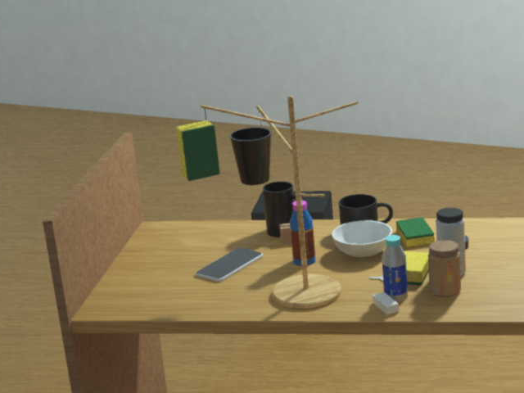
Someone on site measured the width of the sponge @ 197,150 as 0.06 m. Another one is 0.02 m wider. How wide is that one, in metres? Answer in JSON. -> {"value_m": 0.08}
